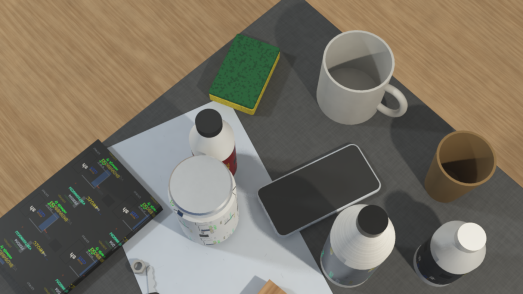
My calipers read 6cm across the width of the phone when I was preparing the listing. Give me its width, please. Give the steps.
Physical size = 6.0 cm (as stated)
Answer: 6.0 cm
